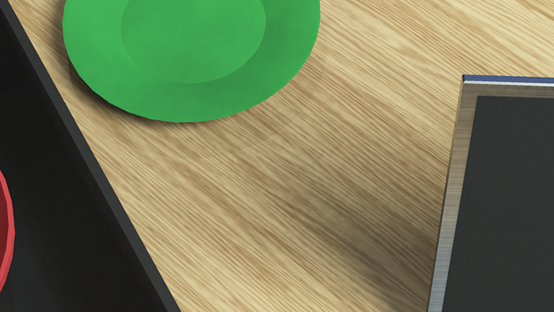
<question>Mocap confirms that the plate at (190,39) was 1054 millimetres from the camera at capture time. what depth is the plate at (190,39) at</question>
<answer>1054 millimetres.</answer>
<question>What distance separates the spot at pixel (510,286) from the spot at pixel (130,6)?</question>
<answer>517 millimetres.</answer>
